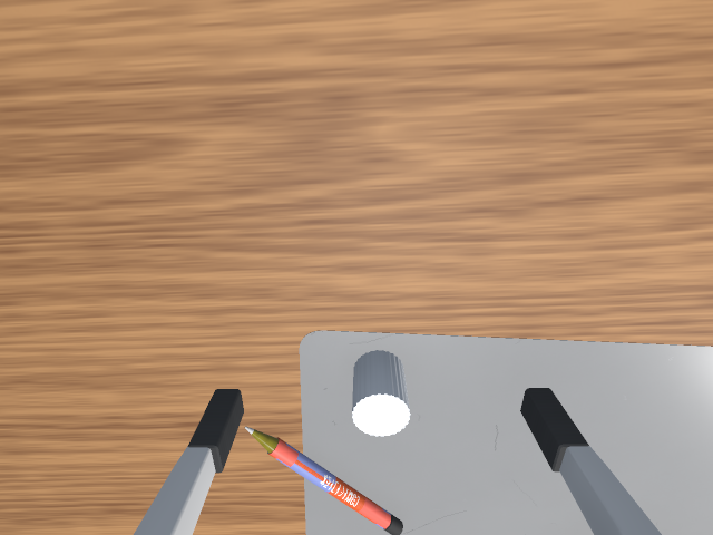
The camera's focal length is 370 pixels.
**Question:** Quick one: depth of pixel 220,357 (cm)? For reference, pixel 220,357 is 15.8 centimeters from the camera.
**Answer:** The camera is 15.8 centimeters from pixel 220,357.

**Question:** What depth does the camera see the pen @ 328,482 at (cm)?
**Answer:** 18.1 centimeters.

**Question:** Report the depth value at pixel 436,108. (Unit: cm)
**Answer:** The camera is 11.5 centimeters from pixel 436,108.

